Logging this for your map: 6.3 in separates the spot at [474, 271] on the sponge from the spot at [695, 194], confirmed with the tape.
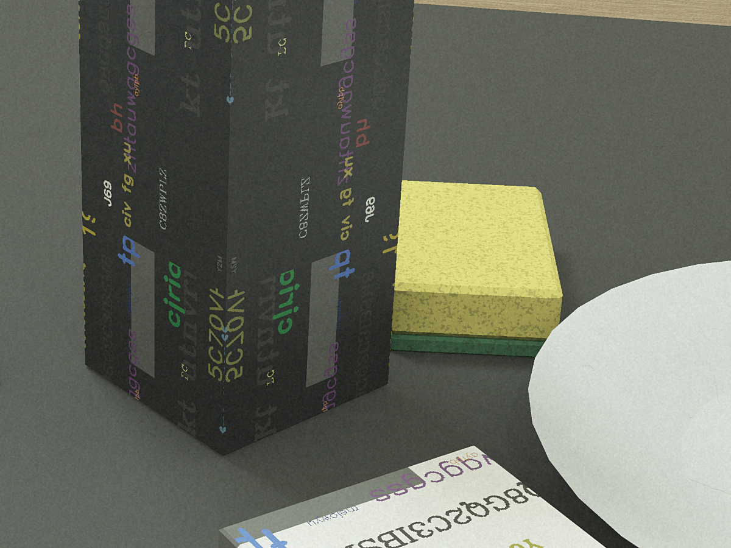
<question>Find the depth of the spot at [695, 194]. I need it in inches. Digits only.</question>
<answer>27.6</answer>
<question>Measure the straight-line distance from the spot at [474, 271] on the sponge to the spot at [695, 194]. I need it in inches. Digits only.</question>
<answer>6.3</answer>
